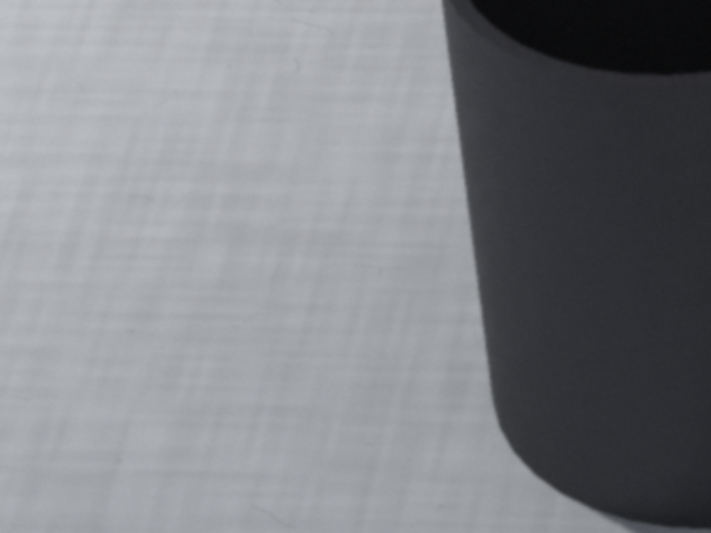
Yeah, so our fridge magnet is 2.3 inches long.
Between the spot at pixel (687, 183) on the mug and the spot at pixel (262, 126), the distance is 6.7 inches.
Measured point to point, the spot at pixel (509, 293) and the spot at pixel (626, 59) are 2.5 inches apart.
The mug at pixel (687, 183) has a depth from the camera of 39.1 inches.
